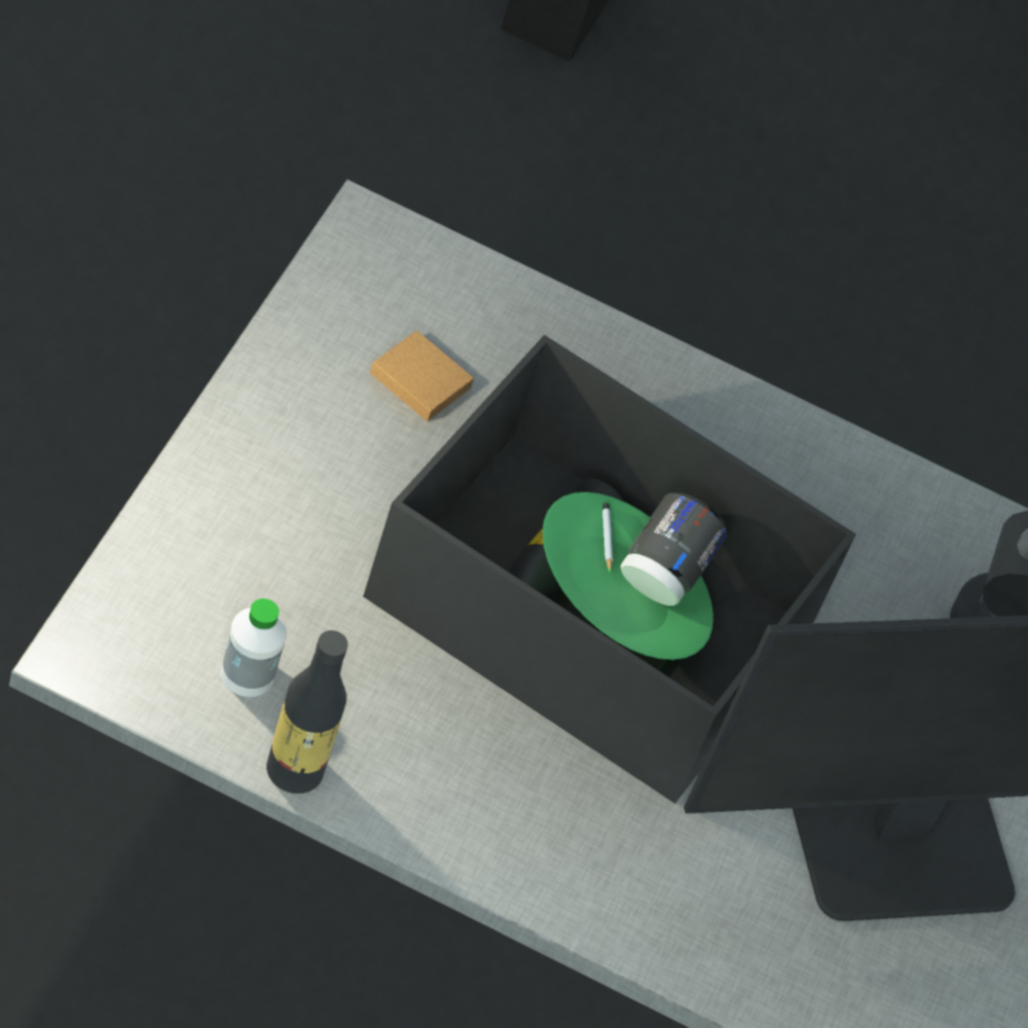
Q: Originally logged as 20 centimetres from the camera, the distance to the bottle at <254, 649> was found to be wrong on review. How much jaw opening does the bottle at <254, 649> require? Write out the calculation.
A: Depth ≈ 372.5 cm
Endpoints: (229, 640), (280, 654)
Apparent span = √((280 − 229)² + (654 − 640)²) = 53 px
Focal length ≈ 3650 px
True span = depth × apparent span / focal length = 372.5 × 53 / 3650 = 5.4 cm
